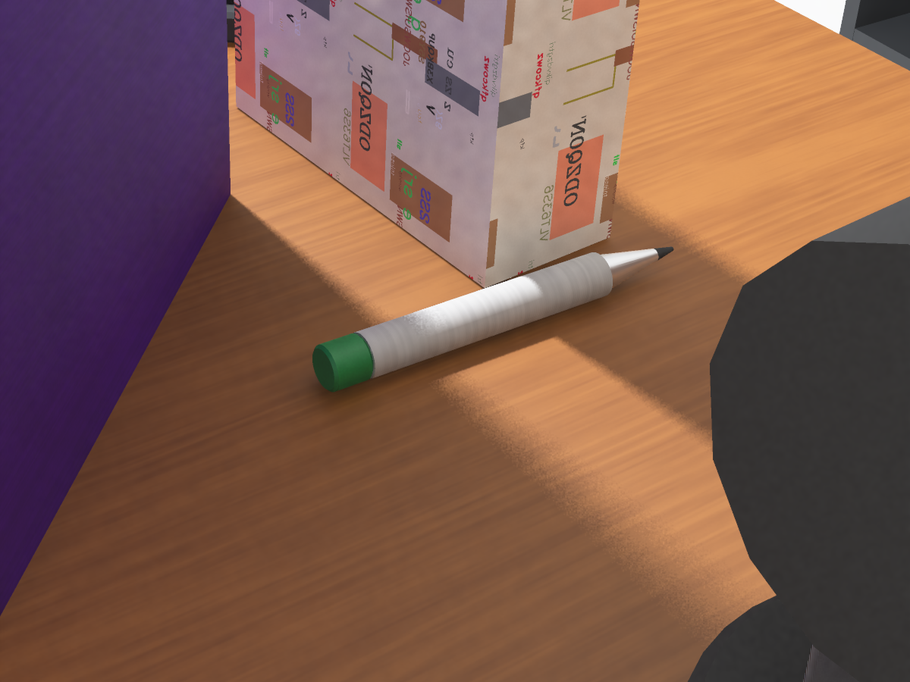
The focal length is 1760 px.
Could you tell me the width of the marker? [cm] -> 1.5 cm
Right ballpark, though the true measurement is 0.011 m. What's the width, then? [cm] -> 1.1 cm
